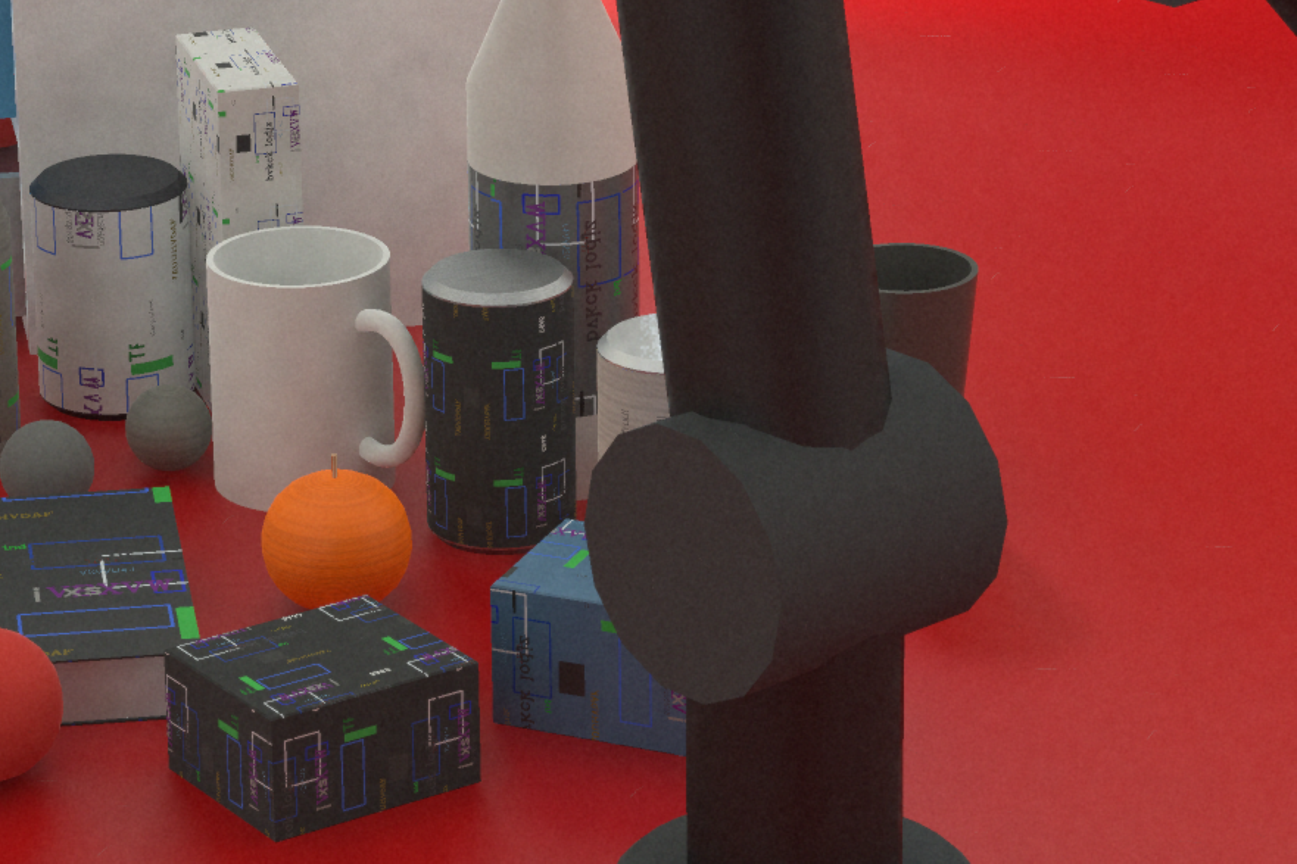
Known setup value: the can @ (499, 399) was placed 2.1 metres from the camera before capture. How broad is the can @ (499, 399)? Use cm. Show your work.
Depth = 210.0 cm (as stated)
Opposite edges: (424, 402), (574, 400)
Span in pixels = √((574 - 424)² + (402 - 400)²) = 150 px
Focal length ≈ 5340 px
Actual span = depth × span in pixels / focal length = 210.0 × 150 / 5340 = 5.9 cm
